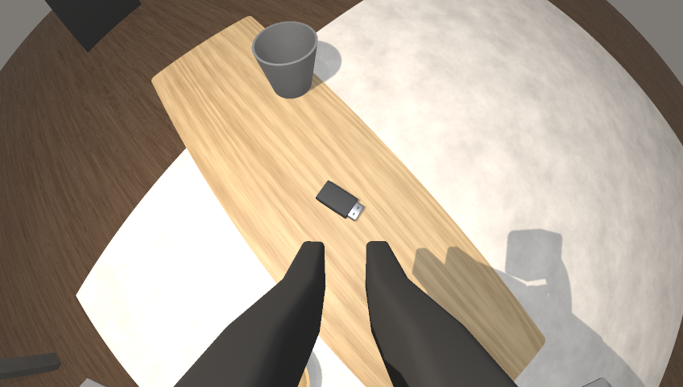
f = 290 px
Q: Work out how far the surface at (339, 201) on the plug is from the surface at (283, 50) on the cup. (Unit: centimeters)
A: 21.5 cm
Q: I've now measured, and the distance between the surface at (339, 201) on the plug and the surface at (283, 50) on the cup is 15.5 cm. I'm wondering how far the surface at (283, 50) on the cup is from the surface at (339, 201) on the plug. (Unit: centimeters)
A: 15.5 cm
